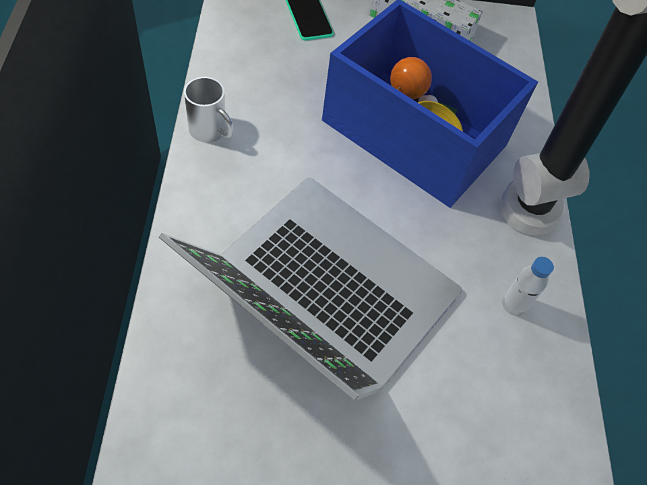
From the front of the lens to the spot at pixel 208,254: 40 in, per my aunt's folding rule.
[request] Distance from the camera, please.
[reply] Depth: 40 in.
